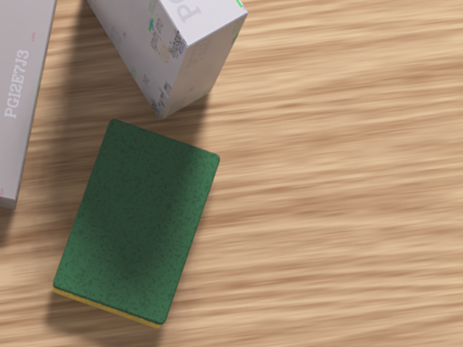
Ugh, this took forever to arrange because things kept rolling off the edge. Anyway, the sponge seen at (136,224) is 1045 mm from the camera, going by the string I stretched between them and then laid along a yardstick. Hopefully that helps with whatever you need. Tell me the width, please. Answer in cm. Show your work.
Distance = 104.5 cm, as given
Endpoints: (80, 204), (192, 243)
Span in pixels = sqrt((192 - 80)**2 + (243 - 204)**2) = 119 px
Focal length ~ 1750 px
Real span = distance * span in pixels / focal length = 104.5 * 119 / 1750 = 7.1 cm
